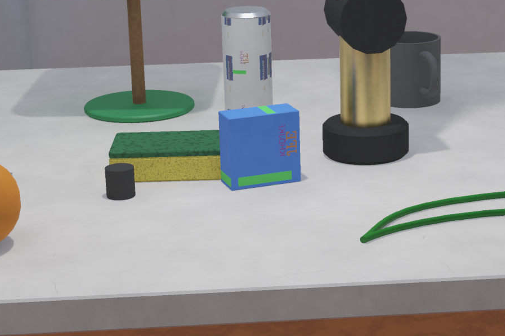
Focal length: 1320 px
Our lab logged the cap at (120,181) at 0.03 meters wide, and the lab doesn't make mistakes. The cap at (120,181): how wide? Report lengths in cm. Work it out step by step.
Actual size: about 3.0 cm (from the question)
So the width is 3.0 cm.
